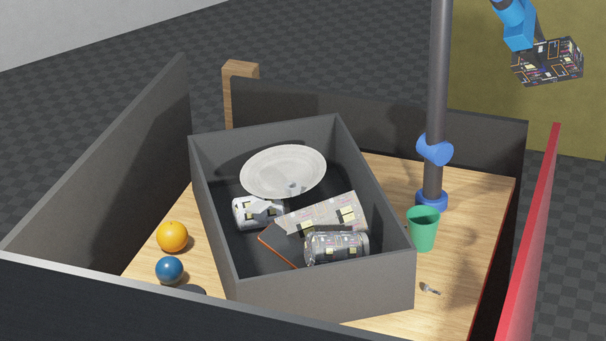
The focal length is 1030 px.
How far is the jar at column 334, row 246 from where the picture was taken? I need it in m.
The jar at column 334, row 246 sits about 2.28 m away.
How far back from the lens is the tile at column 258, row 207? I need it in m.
Looks like 2.49 m.
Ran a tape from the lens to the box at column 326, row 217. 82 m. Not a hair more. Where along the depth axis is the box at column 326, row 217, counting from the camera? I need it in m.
About 2.38 m, going by the photo. Is 82 m a typo?
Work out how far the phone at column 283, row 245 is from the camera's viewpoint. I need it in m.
The depth is 2.35 m.
